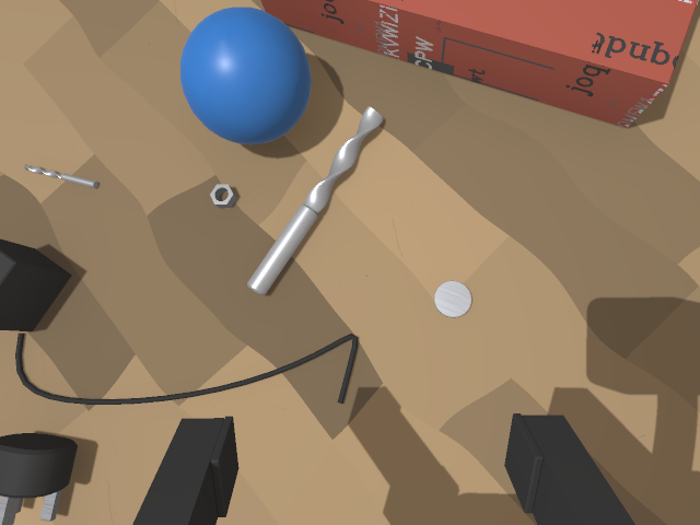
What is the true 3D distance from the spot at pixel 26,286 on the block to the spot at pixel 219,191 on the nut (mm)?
119 mm

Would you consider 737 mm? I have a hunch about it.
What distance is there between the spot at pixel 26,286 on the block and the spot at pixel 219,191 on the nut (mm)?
119 mm

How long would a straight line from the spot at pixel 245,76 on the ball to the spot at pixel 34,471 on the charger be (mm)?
226 mm

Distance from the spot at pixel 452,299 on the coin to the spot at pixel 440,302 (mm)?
7 mm

